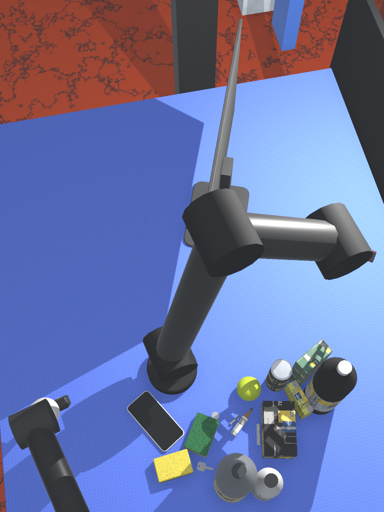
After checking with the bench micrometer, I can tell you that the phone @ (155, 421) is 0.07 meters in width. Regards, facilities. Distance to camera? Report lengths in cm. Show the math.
True size ≈ 7.0 cm (as stated)
Edge pixels: (144, 430), (166, 411)
Size in pixels = √((166 − 144)² + (430 − 411)²) = 29 px
Focal length ≈ 630 px
Distance = focal length × true size ÷ size in pixels = 630 × 7.0 ÷ 29 = 152.1 cm
